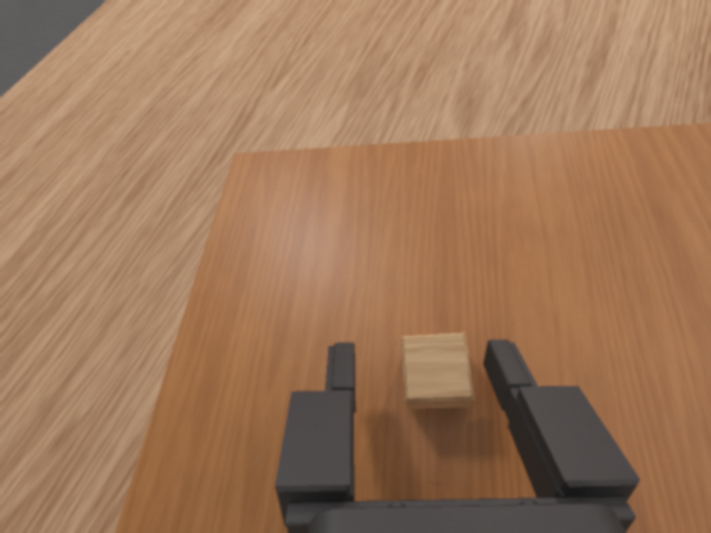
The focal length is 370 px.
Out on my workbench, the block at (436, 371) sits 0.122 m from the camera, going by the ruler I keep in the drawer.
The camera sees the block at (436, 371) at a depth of 0.122 m.
